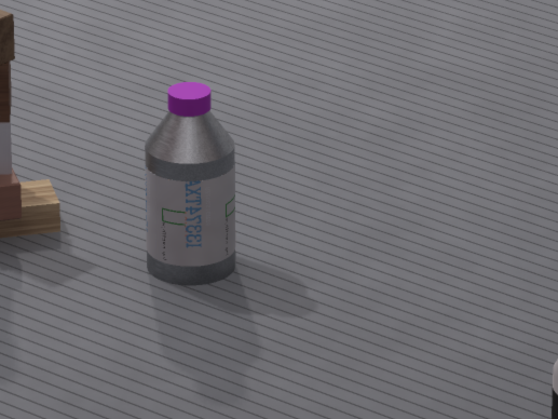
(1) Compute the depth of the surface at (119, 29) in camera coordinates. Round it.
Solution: 3.4 m
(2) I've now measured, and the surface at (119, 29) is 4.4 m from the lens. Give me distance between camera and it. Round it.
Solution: 4.4 m
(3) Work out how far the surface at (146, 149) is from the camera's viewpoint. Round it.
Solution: 3.9 m
